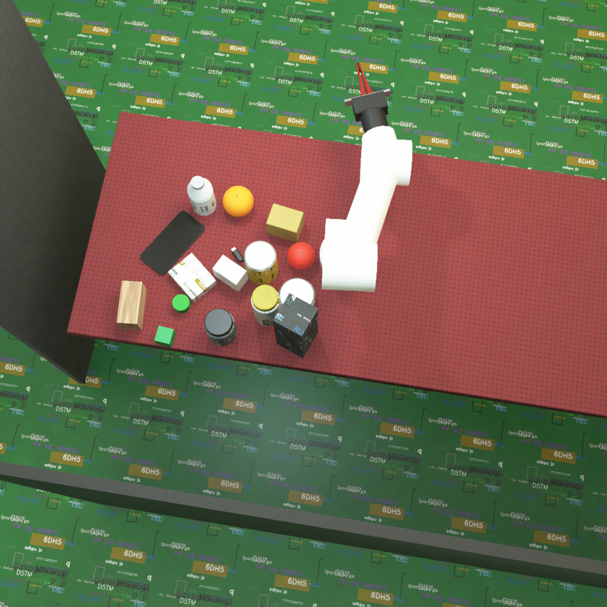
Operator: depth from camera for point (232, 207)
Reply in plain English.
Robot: Close to 2.1 metres.
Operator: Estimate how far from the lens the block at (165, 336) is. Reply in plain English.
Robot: The camera is 2 metres from the block at (165, 336).
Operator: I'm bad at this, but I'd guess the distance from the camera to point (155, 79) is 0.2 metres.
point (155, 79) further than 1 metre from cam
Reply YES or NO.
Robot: YES
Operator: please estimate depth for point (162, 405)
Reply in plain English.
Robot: 2.7 metres or so.
